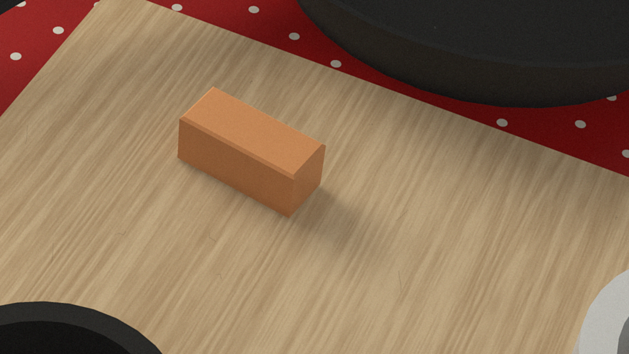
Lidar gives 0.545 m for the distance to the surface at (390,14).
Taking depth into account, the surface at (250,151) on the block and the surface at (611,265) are 0.117 m apart.
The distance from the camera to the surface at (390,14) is 0.545 m.
